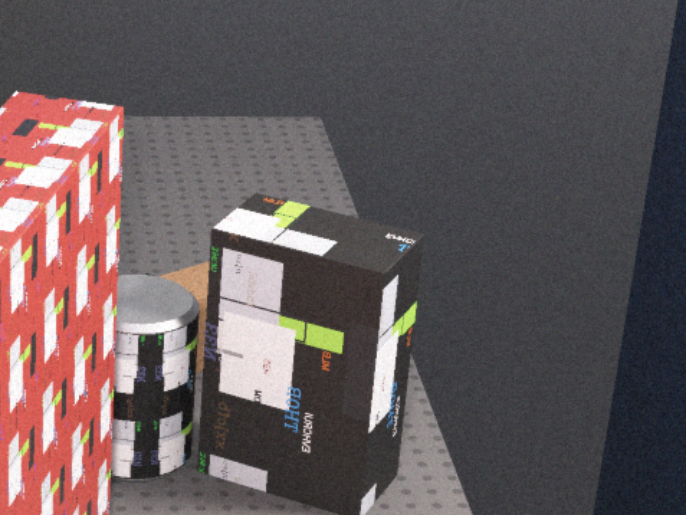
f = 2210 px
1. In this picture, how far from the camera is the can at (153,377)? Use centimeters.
132 cm
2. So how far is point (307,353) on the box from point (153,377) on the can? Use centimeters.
9 cm
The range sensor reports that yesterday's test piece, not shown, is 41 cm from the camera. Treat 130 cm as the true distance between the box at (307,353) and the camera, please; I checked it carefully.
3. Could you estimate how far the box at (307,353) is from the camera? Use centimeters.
130 cm
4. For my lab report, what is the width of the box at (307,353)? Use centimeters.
12 cm
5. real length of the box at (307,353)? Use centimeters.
18 cm
